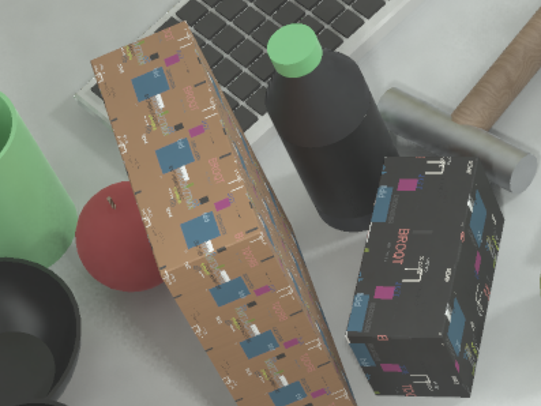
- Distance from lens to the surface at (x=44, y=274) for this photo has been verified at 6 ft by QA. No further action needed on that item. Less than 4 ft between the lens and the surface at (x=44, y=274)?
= No
